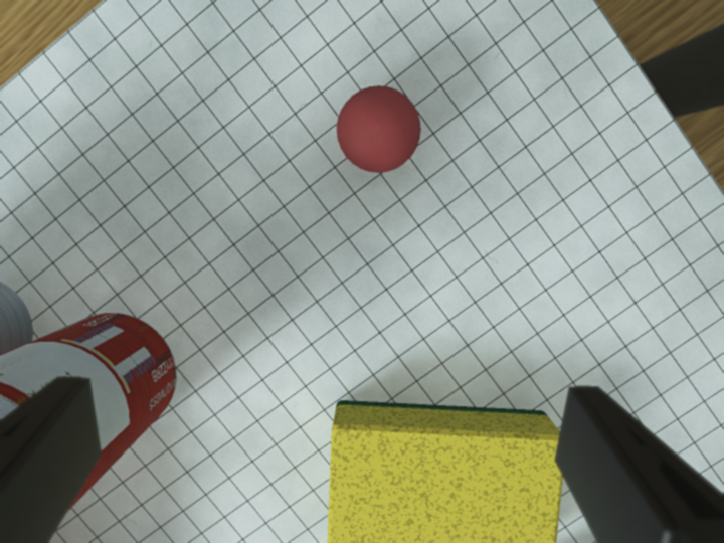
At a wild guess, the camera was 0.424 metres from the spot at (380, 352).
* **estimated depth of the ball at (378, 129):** 0.248 metres.
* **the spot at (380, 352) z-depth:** 0.303 metres.
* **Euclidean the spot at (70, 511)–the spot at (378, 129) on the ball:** 0.271 metres.
